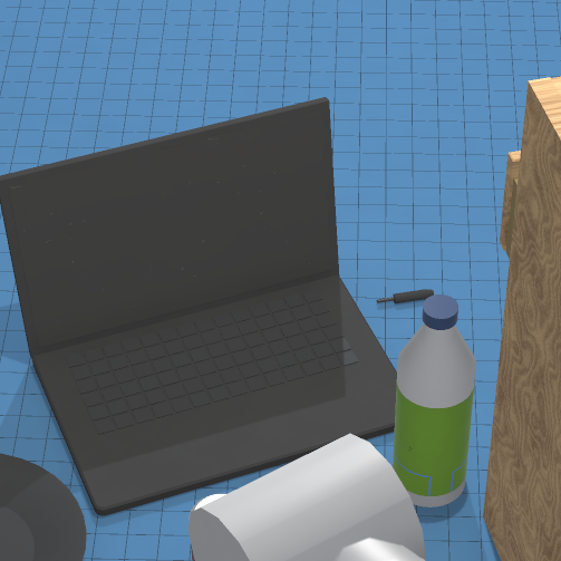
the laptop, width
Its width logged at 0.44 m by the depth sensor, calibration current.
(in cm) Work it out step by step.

True span = 44.0 cm (from the question)
There's nothing to calculate: the width is 44.0 cm.
